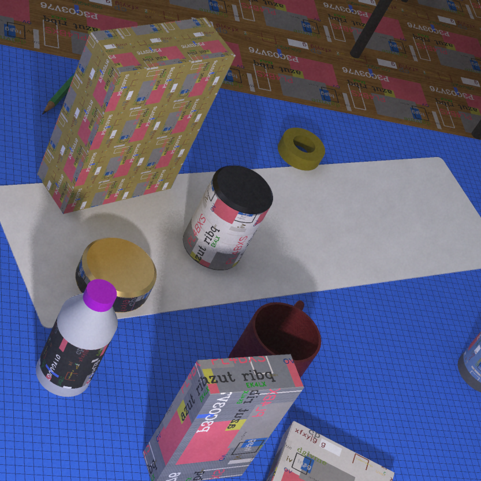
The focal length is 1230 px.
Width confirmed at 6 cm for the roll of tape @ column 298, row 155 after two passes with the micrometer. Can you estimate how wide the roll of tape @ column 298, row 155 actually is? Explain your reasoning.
True size ≈ 6.0 cm (given)
No estimate is needed, so the answer is 6.0 cm.
